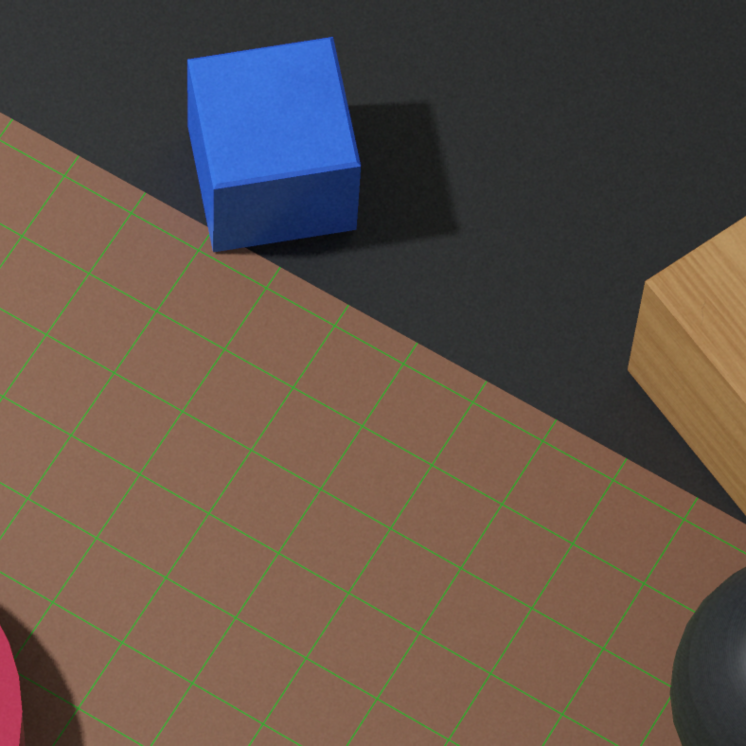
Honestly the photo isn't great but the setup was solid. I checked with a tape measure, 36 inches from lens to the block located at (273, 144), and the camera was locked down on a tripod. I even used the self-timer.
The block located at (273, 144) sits 36 inches from the camera.
